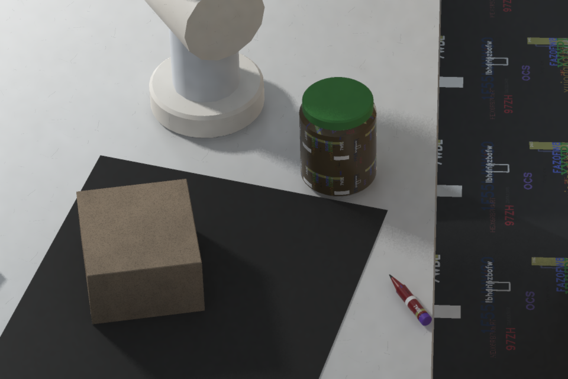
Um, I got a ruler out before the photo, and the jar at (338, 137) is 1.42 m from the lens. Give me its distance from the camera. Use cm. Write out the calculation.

Distance from the camera = 142.0 cm, as given
So the depth is 142.0 cm.
